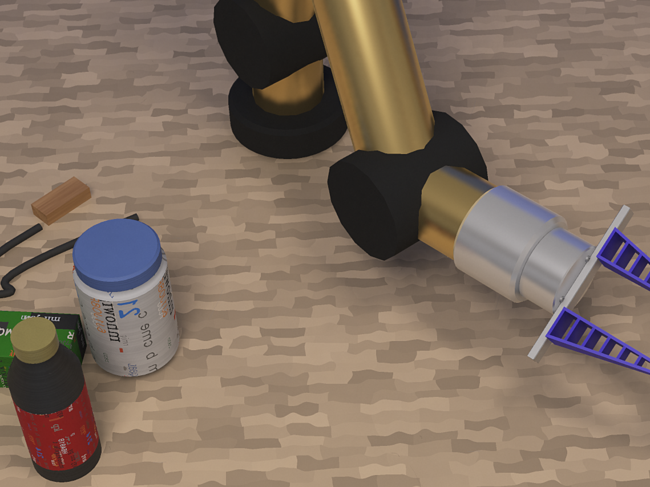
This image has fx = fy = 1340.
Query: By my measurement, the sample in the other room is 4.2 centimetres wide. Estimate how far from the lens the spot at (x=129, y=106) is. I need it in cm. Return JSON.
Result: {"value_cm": 126.8}
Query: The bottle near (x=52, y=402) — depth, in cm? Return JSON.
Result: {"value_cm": 90.8}
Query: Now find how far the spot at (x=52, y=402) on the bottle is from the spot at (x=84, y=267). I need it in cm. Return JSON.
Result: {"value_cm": 10.9}
